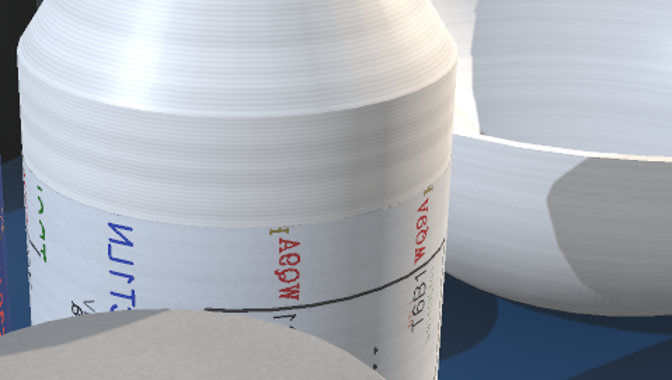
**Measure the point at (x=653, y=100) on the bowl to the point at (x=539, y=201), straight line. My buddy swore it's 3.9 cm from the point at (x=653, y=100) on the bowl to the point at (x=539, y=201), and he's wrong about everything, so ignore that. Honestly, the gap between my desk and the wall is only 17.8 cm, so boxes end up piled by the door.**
15.8 cm.

